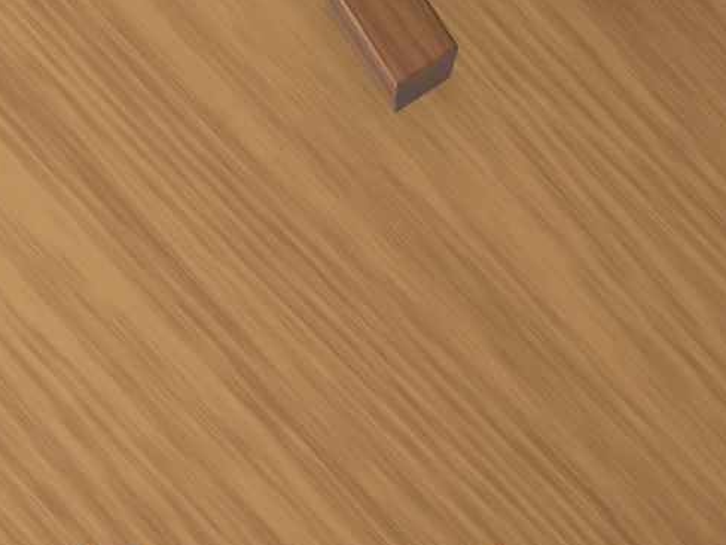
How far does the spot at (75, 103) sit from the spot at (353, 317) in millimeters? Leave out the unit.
153
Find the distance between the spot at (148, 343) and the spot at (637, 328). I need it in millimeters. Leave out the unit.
210
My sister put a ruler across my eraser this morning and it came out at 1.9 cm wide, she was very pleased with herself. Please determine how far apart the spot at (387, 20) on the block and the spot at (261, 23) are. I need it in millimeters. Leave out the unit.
72
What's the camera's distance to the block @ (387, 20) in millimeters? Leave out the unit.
279
